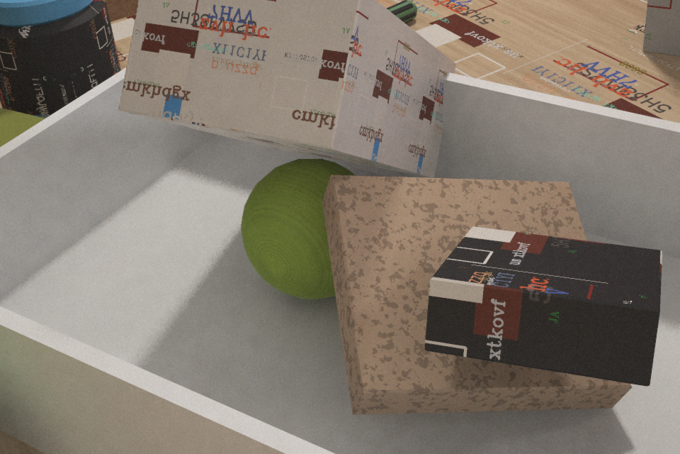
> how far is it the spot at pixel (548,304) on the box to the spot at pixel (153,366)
~0.216 metres
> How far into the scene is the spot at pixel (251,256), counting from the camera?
~0.506 metres
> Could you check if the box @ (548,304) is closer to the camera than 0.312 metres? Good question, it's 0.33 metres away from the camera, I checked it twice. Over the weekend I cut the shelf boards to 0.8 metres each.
No
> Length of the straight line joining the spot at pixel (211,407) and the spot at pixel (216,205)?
~0.228 metres
